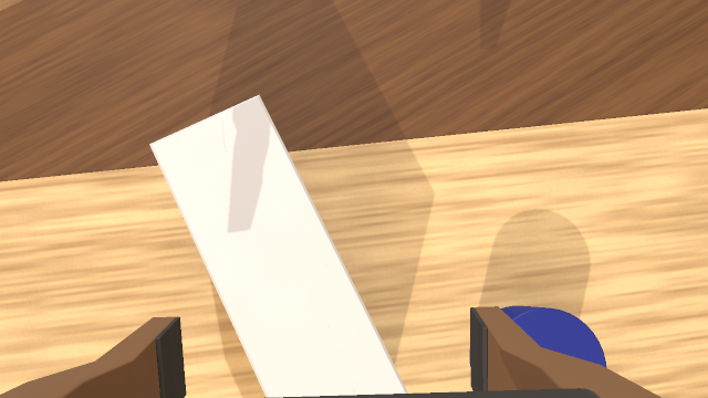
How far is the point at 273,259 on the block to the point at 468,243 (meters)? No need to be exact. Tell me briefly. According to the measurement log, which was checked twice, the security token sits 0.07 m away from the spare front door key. I get 0.1 m.
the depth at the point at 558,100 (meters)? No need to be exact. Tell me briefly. The point at 558,100 sits about 0.25 m away.
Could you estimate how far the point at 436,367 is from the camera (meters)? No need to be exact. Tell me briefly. I'd say 0.23 m.
